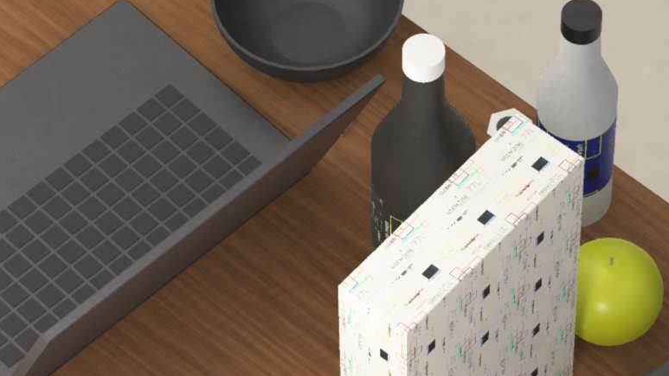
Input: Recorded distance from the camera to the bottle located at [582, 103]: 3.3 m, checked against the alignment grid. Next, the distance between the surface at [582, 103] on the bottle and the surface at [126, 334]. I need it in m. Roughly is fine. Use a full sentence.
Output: The 3D distance between the surface at [582, 103] on the bottle and the surface at [126, 334] comes to 0.4 m.
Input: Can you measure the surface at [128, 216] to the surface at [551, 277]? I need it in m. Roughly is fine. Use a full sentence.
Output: The direct distance between the surface at [128, 216] and the surface at [551, 277] works out to 0.4 m.
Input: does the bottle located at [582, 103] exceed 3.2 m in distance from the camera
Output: yes
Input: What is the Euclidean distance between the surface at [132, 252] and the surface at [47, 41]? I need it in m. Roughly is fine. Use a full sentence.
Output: The direct distance between the surface at [132, 252] and the surface at [47, 41] works out to 0.2 m.
